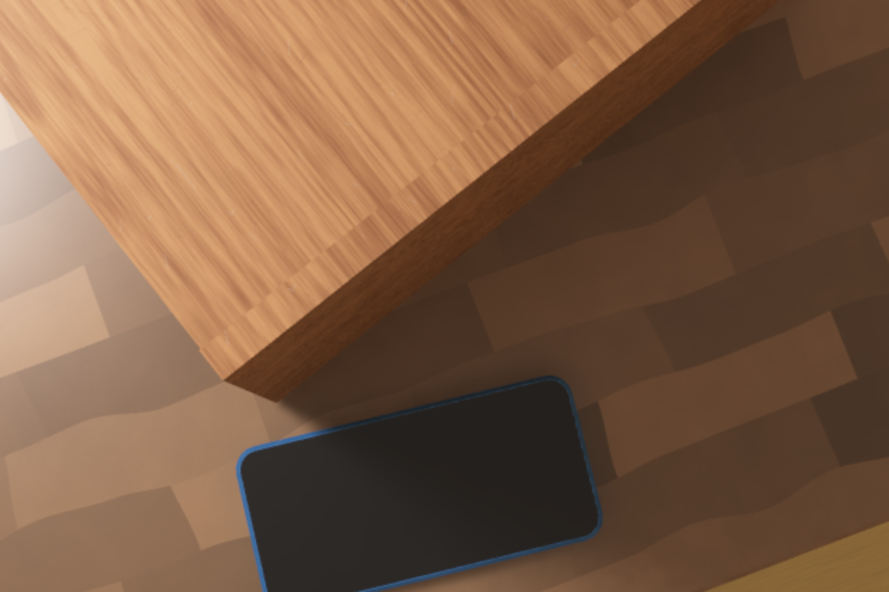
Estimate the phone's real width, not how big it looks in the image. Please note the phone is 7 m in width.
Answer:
That 7 m doesn't fit this picture. I'd estimate 7 cm.
